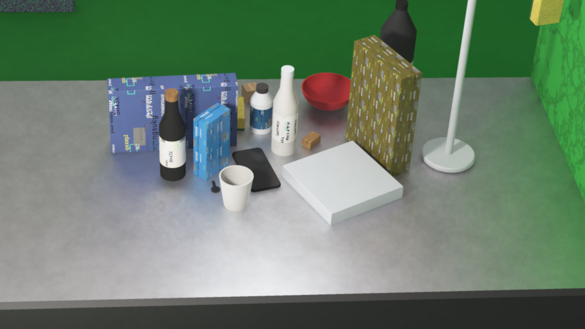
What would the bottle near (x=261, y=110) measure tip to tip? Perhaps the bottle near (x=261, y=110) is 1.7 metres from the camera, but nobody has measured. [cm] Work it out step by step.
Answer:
Distance from the camera ≈ 297.5 cm
Endpoints: (260, 134), (262, 82)
Span in the image = √((262 − 260)² + (134 − 82)²) = 52 px
Focal length ≈ 1220 px
True span = distance from the camera × span in the image / focal length = 297.5 × 52 / 1220 = 12.7 cm
